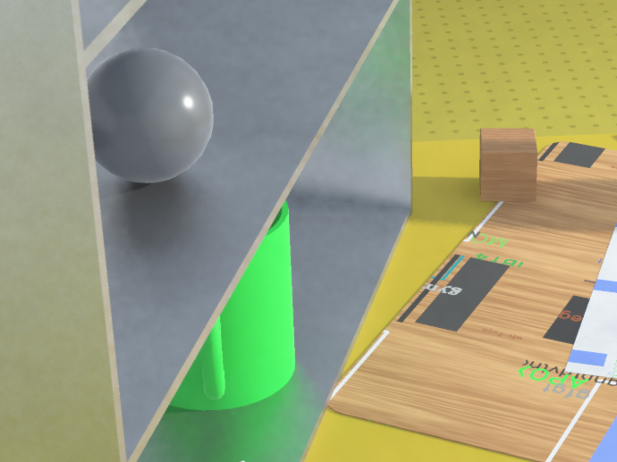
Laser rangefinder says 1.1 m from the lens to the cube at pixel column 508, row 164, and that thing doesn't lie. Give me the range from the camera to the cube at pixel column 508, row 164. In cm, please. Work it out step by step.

Distance from the camera = 110.0 cm (your figure)
Answer: 110.0 cm
